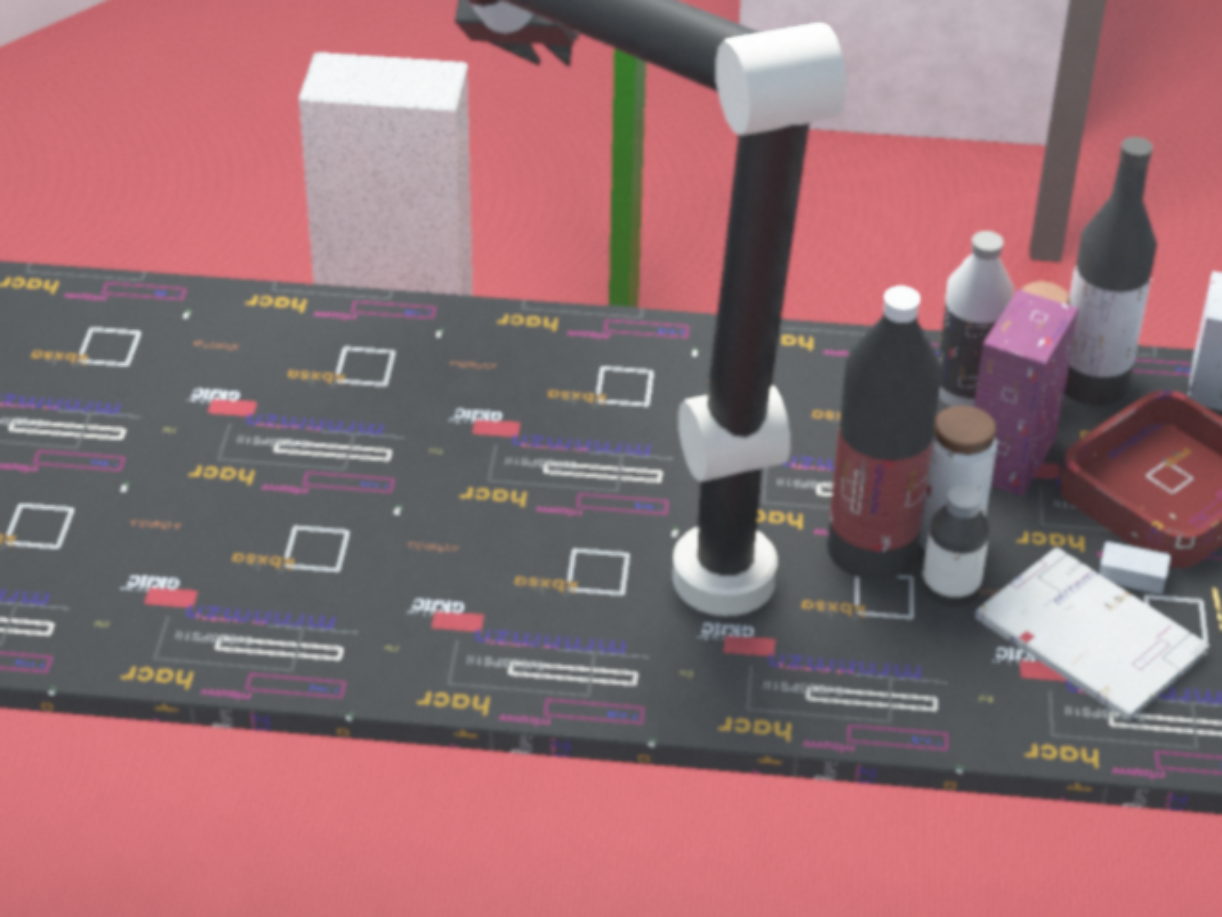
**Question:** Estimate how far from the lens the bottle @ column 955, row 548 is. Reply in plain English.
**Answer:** Close to 2.29 m.

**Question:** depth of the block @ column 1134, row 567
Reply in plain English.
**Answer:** Close to 2.35 m.

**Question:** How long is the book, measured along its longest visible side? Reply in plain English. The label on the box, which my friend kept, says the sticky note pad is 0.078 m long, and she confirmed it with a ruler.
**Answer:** It's 0.18 m long.

